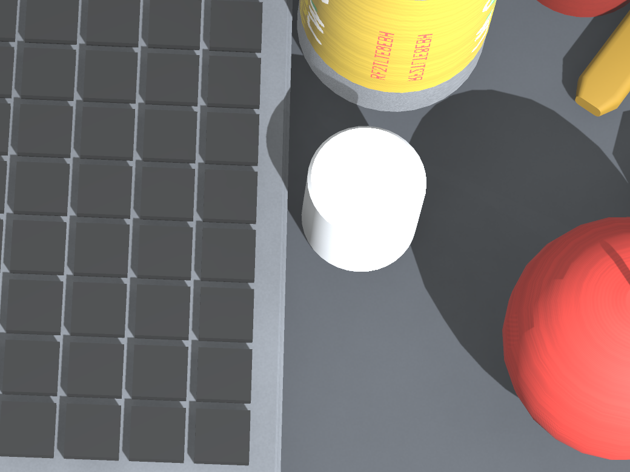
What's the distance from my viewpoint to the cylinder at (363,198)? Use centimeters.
~83.2 centimeters
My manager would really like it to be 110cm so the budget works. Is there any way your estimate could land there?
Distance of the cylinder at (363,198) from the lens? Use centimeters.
~83.2 centimeters
